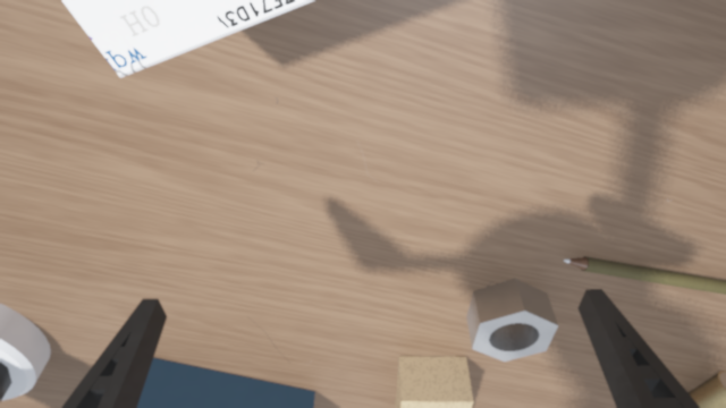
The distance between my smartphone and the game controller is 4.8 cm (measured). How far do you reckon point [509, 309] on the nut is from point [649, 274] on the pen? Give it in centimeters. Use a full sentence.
The distance from point [509, 309] on the nut to point [649, 274] on the pen is 6.9 cm.
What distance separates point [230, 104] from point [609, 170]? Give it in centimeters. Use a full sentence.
A string stretched from point [230, 104] to point [609, 170] would measure 15.5 cm.
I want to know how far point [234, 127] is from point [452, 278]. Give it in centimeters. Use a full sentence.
The vector from point [234, 127] to point [452, 278] has a length of 13 cm.
